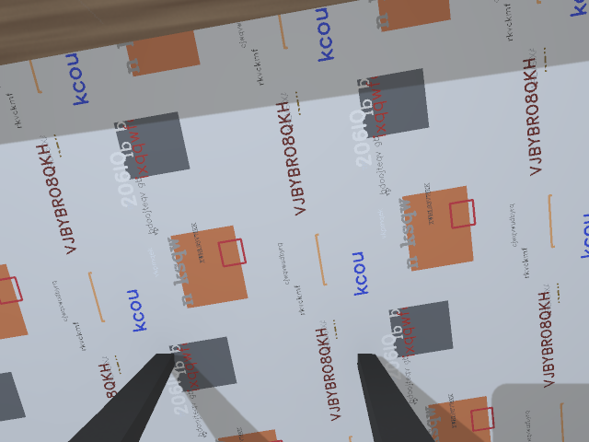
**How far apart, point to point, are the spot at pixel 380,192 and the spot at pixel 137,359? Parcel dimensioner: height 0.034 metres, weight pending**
0.087 metres.

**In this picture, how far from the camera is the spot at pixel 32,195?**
0.135 metres.

